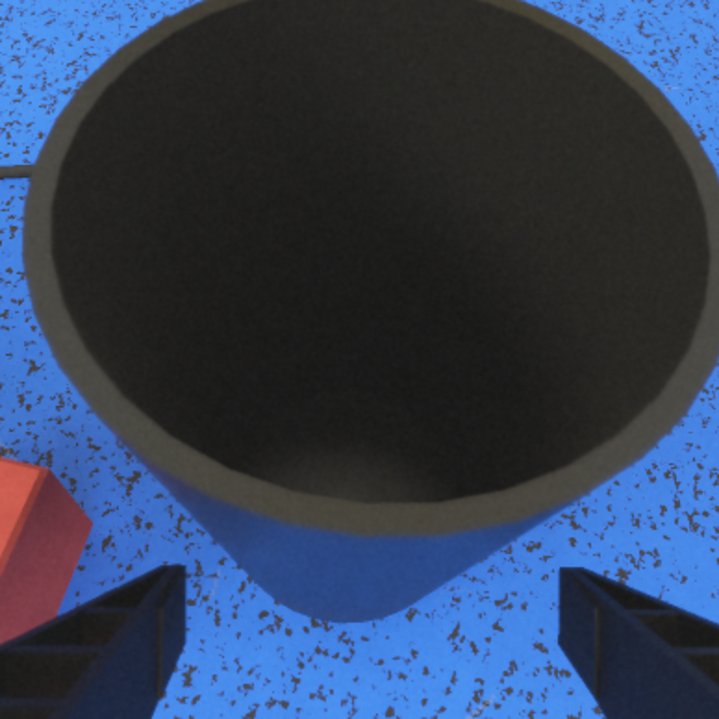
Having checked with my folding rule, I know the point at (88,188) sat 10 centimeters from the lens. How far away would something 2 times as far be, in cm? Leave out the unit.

20

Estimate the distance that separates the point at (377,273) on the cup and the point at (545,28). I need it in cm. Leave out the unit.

6.6

